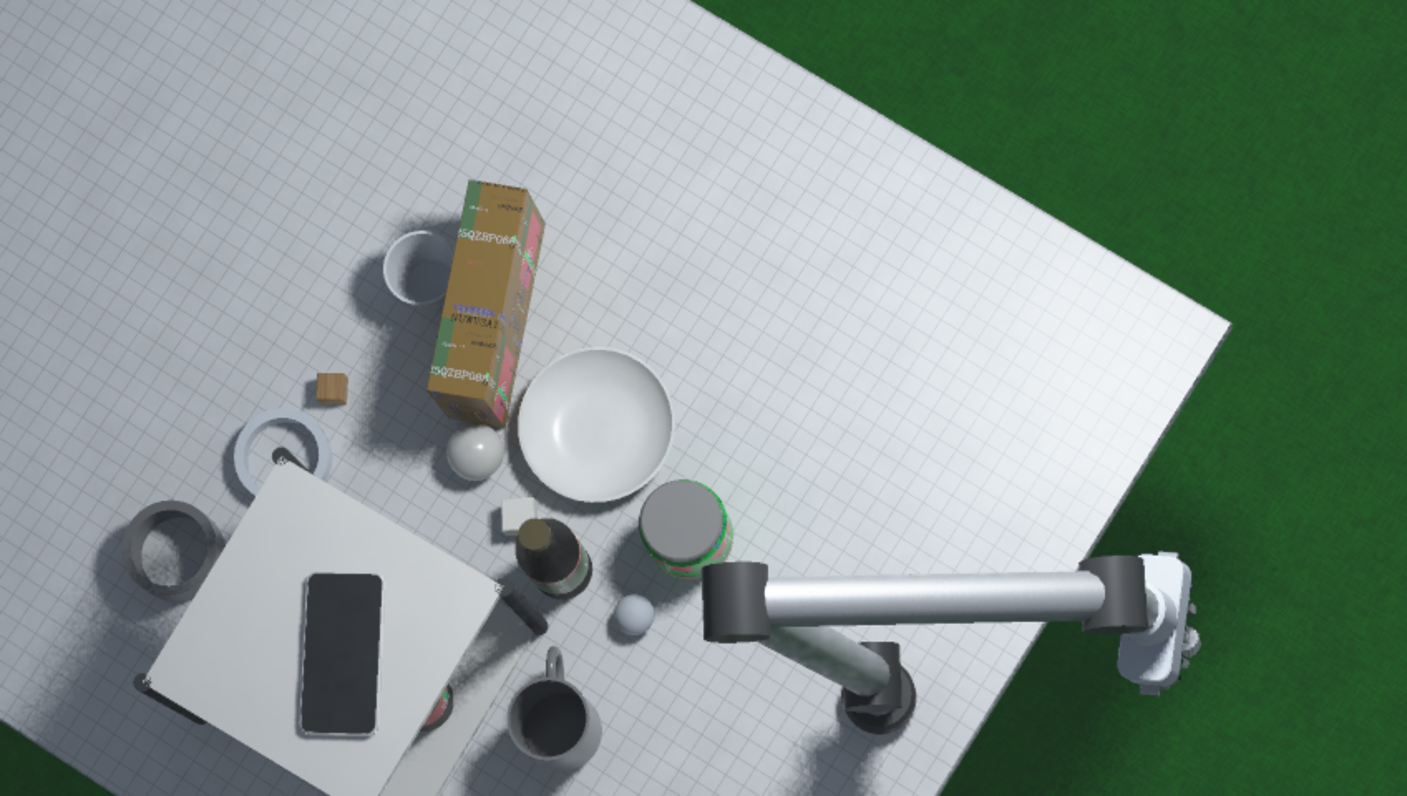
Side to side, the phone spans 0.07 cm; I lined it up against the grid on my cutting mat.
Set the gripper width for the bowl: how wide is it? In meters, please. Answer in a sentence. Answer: That'd be about 0.15m.
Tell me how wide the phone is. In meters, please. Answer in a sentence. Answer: About 0.07m, going by the photo. Is 0.07 cm a typo?
